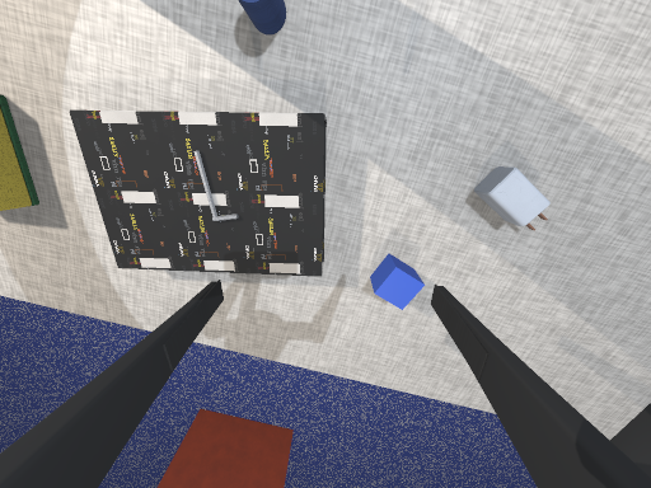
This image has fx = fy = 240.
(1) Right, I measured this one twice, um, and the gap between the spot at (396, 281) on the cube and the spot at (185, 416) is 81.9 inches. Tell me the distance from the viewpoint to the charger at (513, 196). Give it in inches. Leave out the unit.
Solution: 8
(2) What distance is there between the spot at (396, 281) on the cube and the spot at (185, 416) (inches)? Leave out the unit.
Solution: 81.9
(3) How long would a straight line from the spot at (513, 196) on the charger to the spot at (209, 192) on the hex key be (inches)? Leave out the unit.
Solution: 10.3
